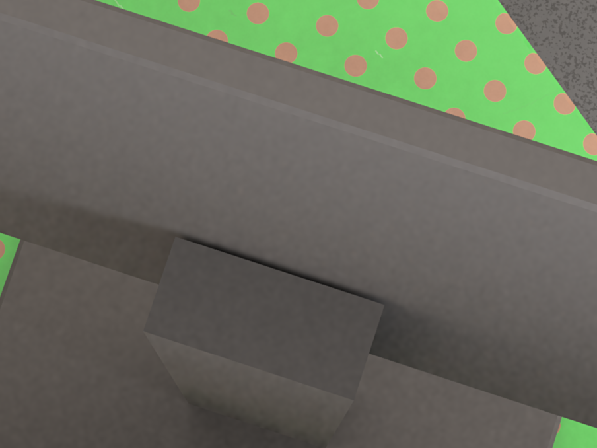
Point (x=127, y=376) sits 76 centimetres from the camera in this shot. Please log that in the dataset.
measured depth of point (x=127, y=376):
76 centimetres
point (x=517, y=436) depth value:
75.8 centimetres
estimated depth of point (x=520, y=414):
76 centimetres
